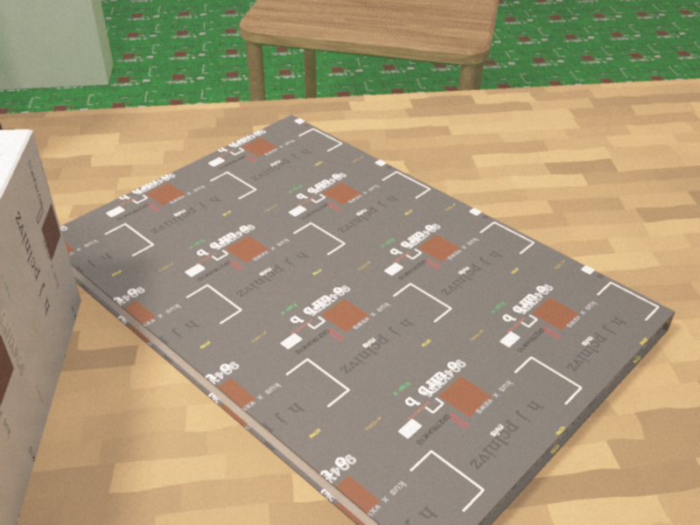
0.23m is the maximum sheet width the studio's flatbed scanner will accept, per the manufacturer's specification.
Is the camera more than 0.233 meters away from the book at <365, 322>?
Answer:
Yep.
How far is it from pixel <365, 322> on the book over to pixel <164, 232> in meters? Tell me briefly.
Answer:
~0.099 meters
